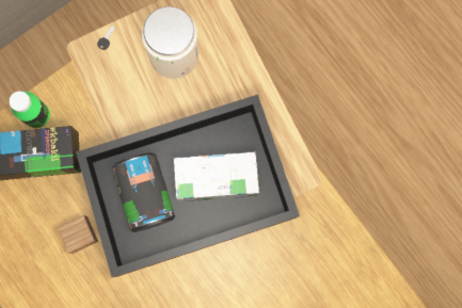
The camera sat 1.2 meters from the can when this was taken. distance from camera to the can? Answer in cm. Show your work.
Distance = 120.0 cm, as given
There's nothing to calculate: the depth is 120.0 cm.
